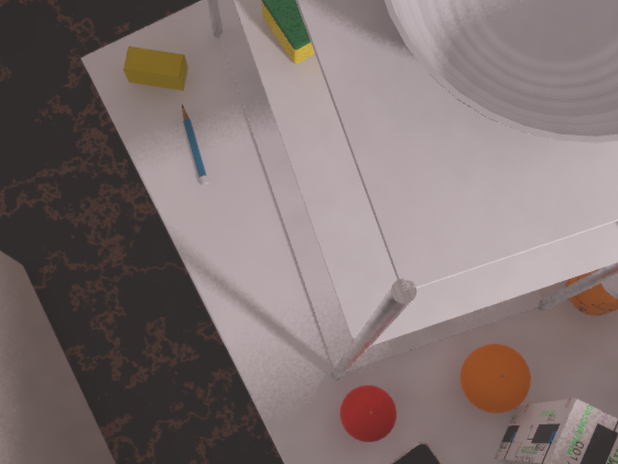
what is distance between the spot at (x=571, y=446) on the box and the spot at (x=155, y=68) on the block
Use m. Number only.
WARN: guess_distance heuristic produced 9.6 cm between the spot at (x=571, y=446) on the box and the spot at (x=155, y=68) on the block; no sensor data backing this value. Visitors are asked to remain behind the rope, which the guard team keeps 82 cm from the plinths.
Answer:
0.629
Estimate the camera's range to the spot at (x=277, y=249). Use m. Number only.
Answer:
1.099
